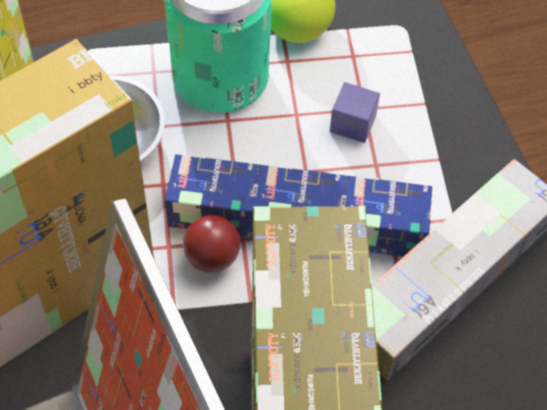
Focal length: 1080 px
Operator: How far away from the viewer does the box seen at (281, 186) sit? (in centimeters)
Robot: 81.4 cm
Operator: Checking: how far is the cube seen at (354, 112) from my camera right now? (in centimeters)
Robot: 86.2 cm
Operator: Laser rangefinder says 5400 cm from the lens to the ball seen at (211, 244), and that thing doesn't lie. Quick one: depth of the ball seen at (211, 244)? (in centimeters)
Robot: Roughly 78.5 cm. The 5400 cm figure must have the wrong number or unit.
